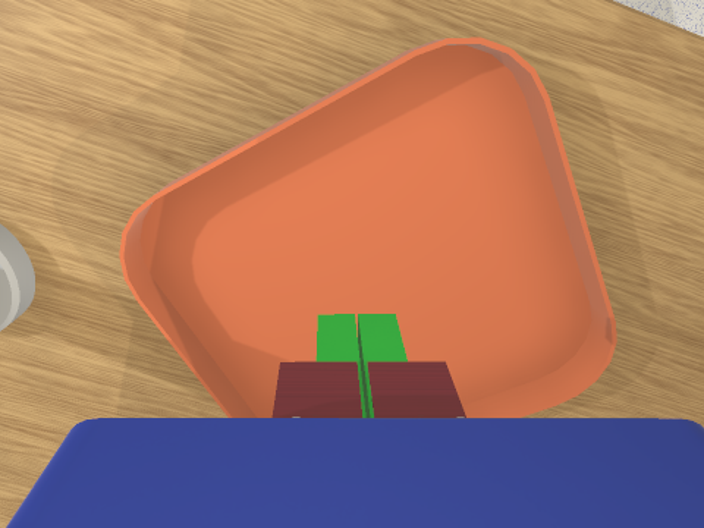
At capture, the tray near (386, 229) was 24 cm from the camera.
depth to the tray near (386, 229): 24 cm.
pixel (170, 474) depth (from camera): 6.4 cm.
